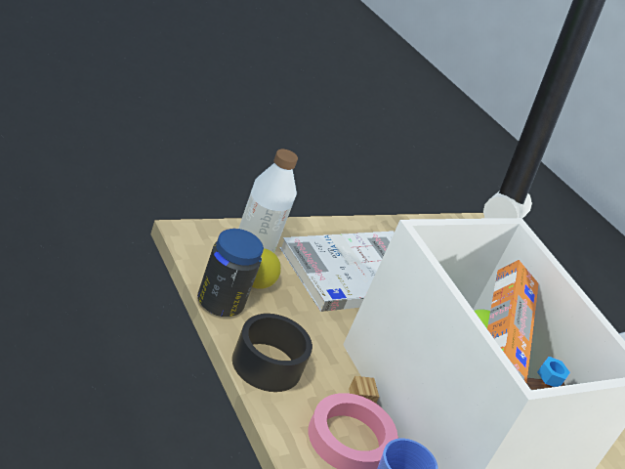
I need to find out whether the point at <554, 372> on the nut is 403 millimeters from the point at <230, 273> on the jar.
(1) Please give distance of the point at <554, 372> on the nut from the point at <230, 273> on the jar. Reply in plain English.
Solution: About 422 millimeters apart.
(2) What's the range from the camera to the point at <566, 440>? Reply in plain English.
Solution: Looks like 1140 millimeters.
